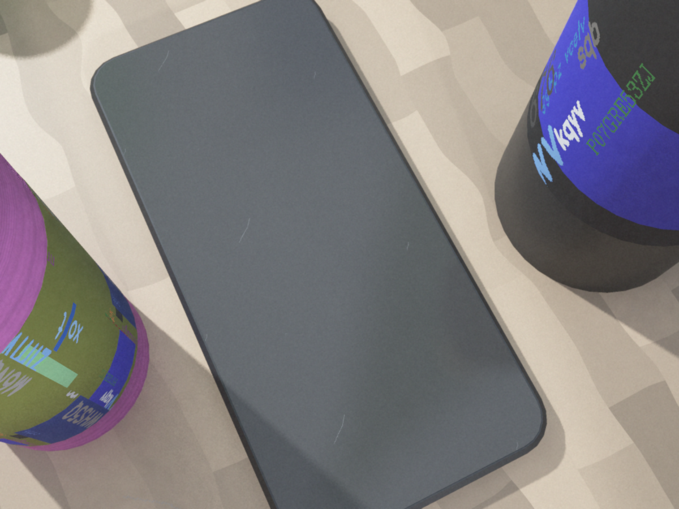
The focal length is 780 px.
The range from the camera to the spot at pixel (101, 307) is 16.9 centimeters.
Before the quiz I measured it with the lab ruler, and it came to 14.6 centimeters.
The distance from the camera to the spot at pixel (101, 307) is 14.6 centimeters.
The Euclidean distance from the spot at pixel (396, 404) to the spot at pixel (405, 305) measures 2.4 centimeters.
